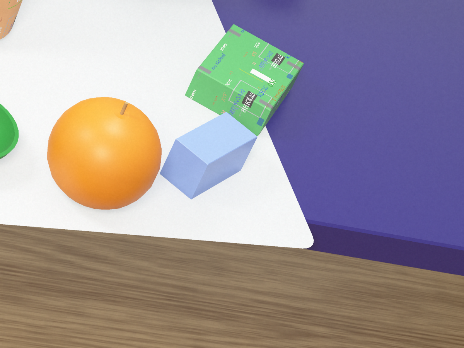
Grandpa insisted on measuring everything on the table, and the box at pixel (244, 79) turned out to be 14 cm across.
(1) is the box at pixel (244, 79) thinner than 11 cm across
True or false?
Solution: False.
